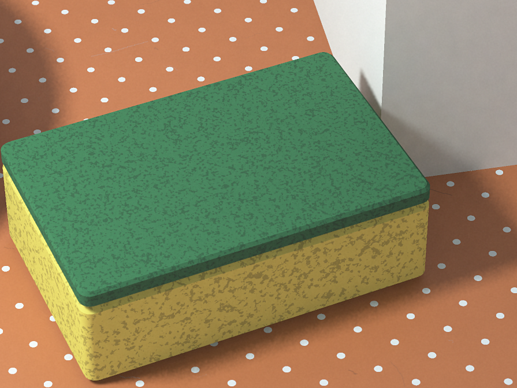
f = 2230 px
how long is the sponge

119mm

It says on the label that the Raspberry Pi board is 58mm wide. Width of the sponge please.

80mm

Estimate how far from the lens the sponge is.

651mm

